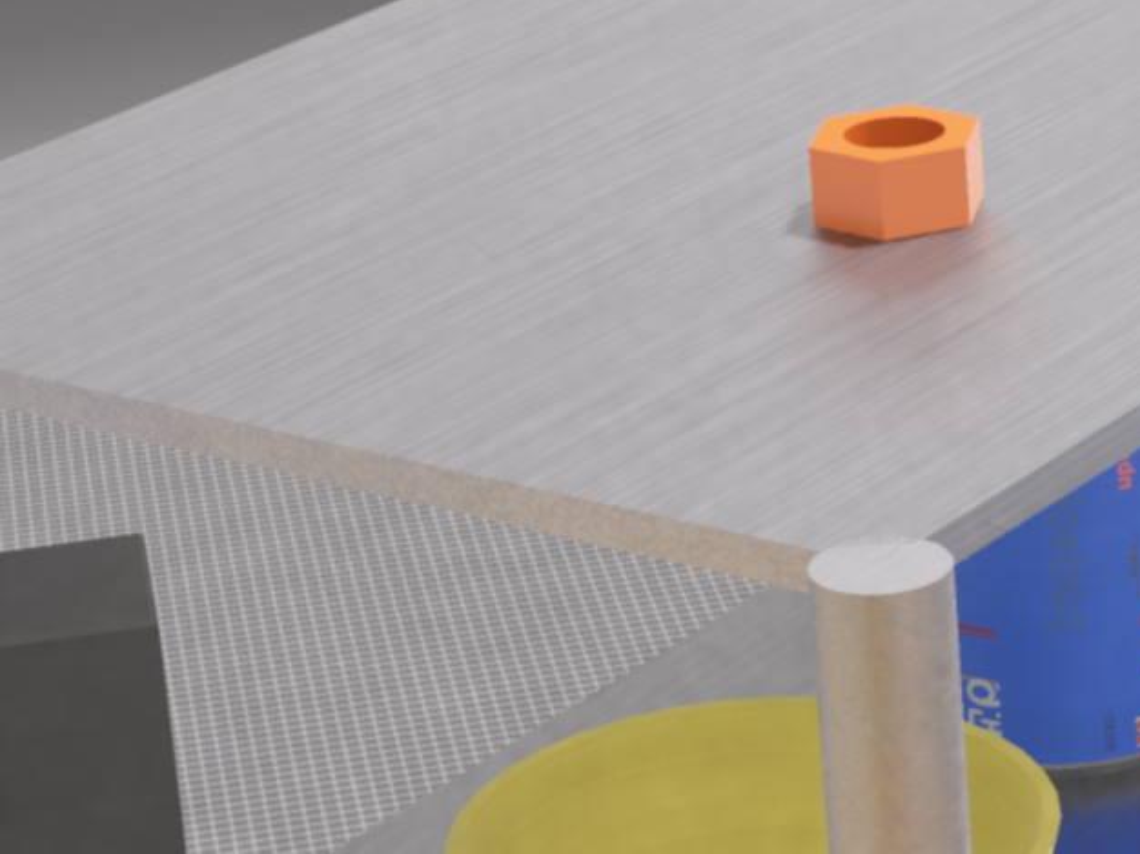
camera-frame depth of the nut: 75.9cm
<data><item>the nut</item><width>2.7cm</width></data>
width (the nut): 2.7cm
